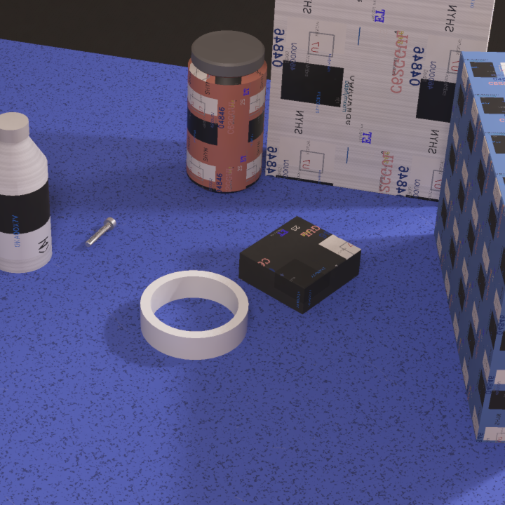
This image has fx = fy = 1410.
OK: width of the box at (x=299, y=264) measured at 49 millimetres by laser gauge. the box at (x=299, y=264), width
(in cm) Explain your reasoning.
Physical size: about 4.9 cm (from the question)
So the width is 4.9 cm.
